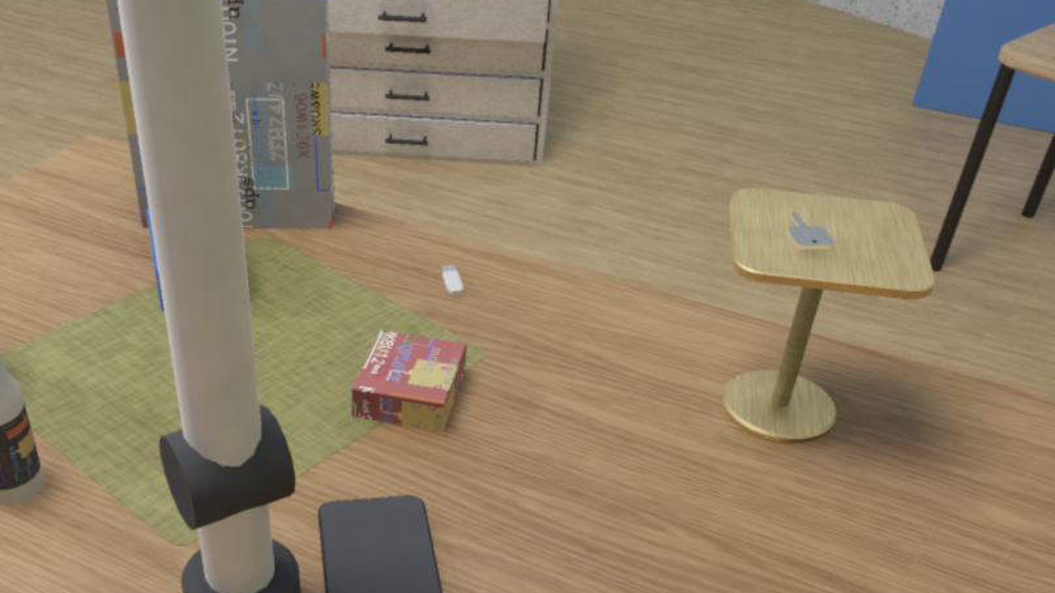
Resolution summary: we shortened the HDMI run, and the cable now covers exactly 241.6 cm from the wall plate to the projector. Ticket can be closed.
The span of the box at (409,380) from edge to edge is 7.8 cm.
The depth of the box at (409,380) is 87.1 cm.
